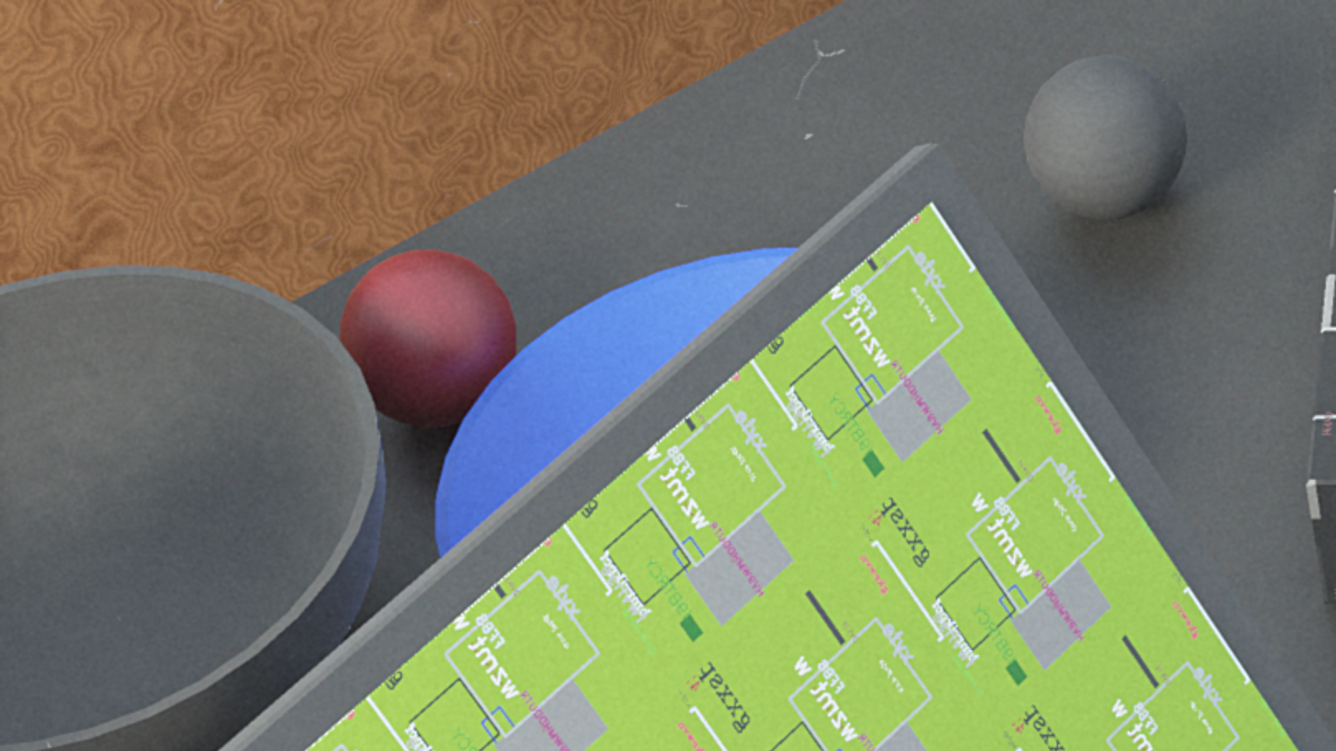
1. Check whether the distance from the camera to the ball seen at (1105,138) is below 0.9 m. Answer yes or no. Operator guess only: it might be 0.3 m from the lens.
No
